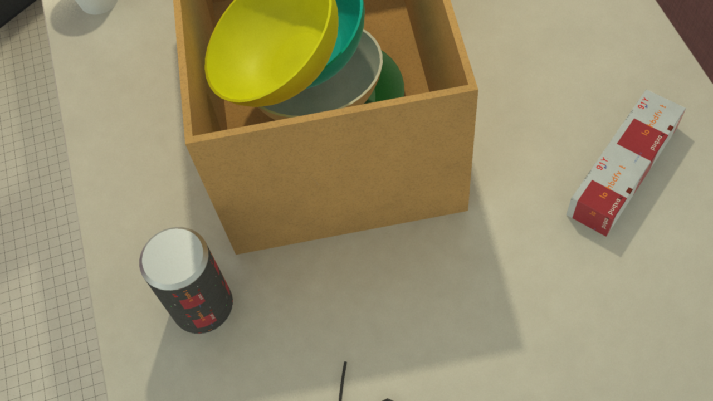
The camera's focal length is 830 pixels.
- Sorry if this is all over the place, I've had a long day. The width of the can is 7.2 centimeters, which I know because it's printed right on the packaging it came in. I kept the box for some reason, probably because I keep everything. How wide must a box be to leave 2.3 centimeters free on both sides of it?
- 11.8 centimeters
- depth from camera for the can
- 88.1 centimeters
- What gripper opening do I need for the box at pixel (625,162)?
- 5.8 centimeters
